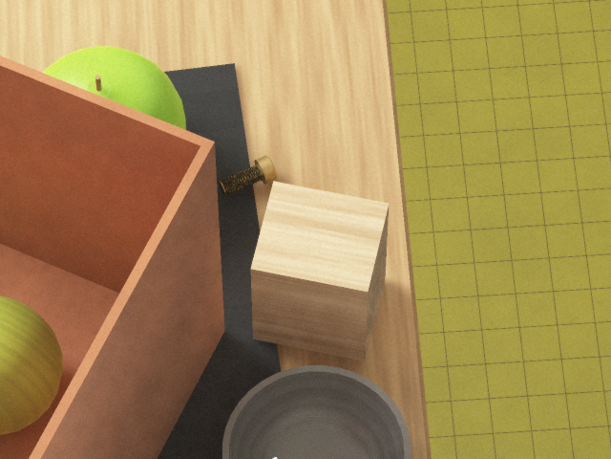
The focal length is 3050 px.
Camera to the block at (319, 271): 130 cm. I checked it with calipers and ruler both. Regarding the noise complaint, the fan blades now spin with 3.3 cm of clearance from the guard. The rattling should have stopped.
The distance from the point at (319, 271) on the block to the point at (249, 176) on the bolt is 10 cm.
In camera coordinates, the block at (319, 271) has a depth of 130 cm.
